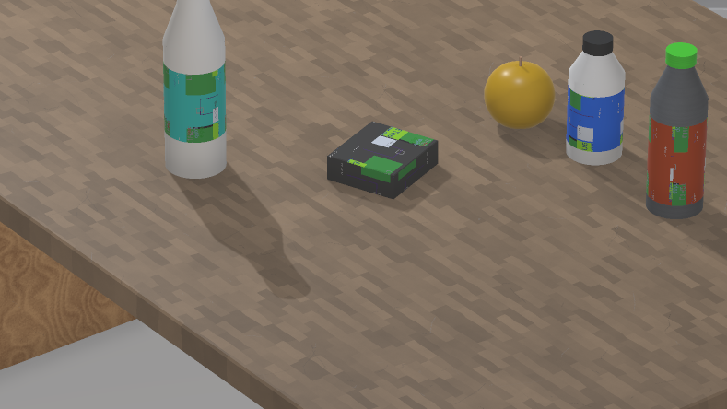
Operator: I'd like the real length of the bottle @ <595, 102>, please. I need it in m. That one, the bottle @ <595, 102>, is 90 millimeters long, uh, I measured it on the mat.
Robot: 0.09 m.
